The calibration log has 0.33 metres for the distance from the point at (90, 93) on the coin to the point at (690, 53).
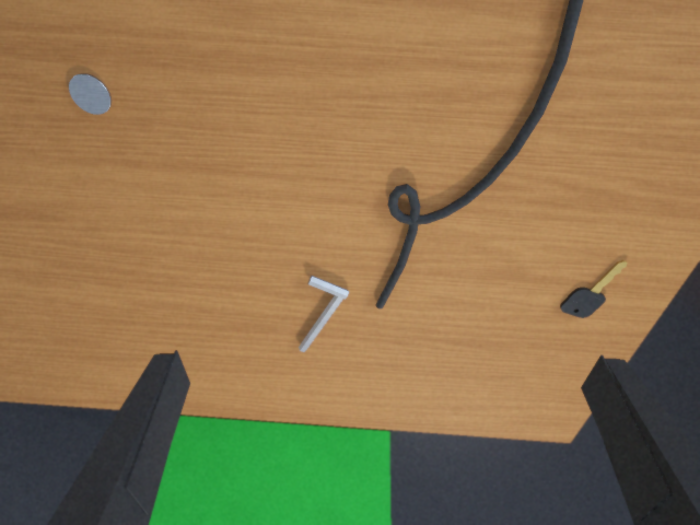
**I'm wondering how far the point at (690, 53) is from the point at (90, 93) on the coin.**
0.33 metres

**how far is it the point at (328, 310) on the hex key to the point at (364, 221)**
0.087 metres

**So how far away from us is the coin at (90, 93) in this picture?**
0.262 metres

